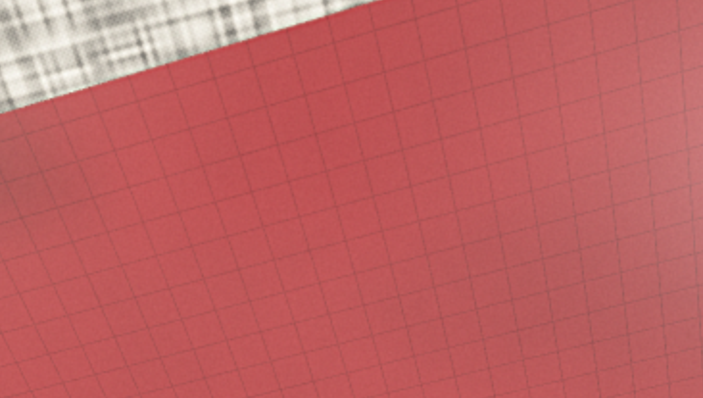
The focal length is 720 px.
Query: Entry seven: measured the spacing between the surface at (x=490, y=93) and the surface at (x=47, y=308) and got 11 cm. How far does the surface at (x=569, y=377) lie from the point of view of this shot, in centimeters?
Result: 17.8
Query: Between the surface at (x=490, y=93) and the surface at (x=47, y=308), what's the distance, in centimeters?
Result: 11
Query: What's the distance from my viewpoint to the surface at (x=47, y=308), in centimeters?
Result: 16.1
